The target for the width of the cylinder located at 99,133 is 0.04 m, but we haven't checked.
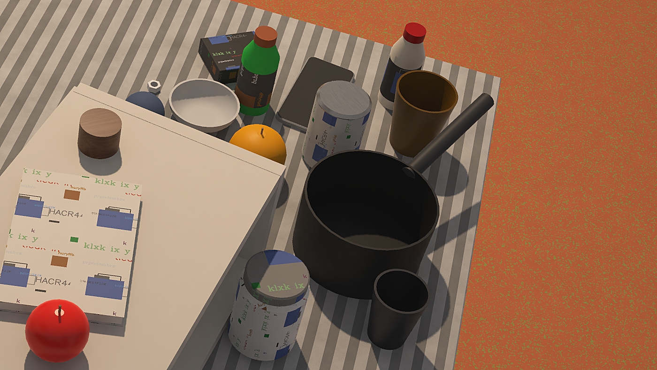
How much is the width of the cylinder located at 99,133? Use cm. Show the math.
Depth ≈ 152.7 cm
Opposite edges: (78, 131), (119, 136)
Apparent size = √((119 − 78)² + (136 − 131)²) = 41 px
Focal length ≈ 1390 px
Actual size = depth × apparent size / focal length = 152.7 × 41 / 1390 = 4.5 cm
